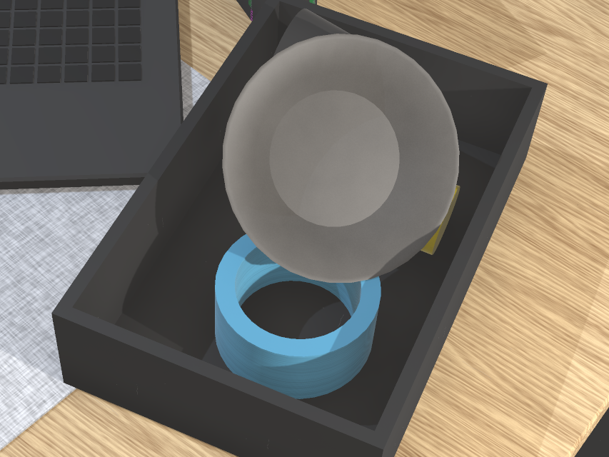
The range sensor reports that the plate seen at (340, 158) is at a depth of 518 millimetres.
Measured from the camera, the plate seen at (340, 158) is 518 millimetres away.
